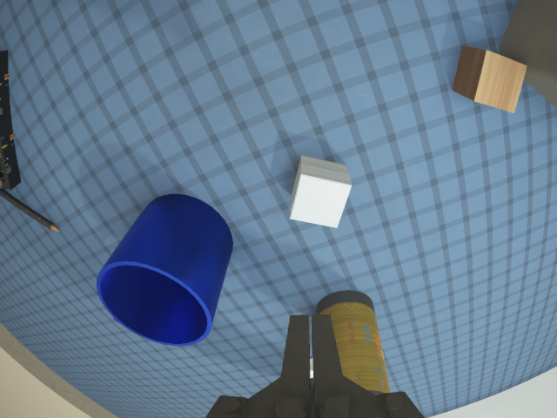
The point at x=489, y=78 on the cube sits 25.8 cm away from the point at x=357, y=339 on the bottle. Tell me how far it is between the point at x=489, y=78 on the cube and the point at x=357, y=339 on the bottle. 25.8 cm
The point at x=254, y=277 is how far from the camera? 33.9 cm
